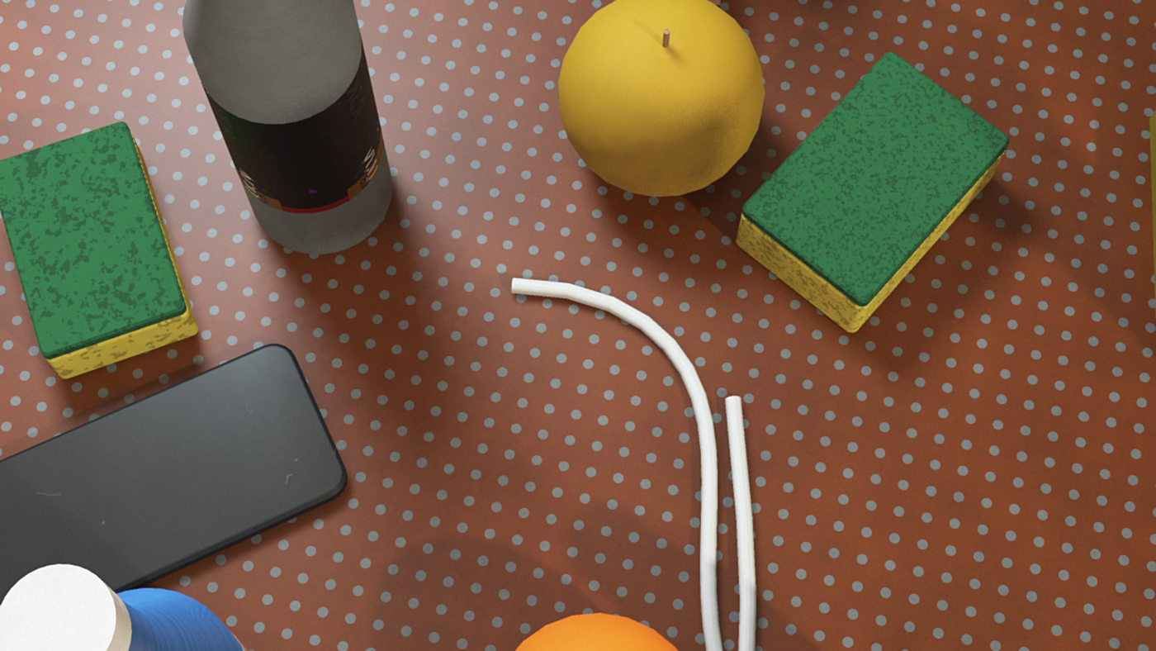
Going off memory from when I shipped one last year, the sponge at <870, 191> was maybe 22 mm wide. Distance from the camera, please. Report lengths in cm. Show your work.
True size ~ 6.6 cm
Edge pixels: (809, 135), (932, 244)
Apparent size = sqrt((932 - 809)**2 + (244 - 135)**2) = 164 px
Focal length ~ 1750 px
Depth = focal length * true size / apparent size = 1750 * 6.6 / 164 = 70.4 cm
